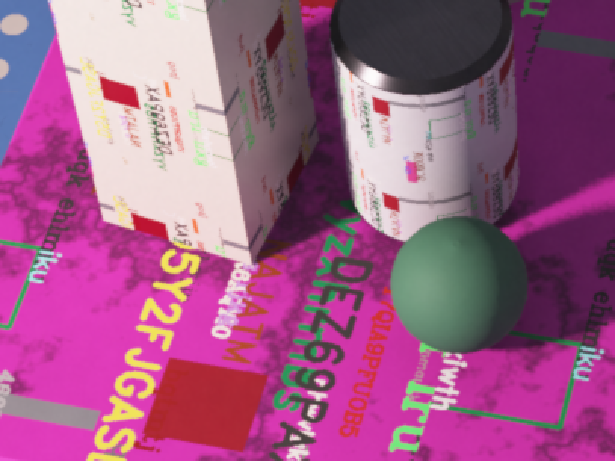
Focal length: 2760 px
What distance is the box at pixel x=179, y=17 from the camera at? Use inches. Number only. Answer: 42
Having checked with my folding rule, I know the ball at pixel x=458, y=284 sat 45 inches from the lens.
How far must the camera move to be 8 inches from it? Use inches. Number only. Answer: 37
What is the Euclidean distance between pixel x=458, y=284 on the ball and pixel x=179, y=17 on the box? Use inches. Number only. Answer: 6
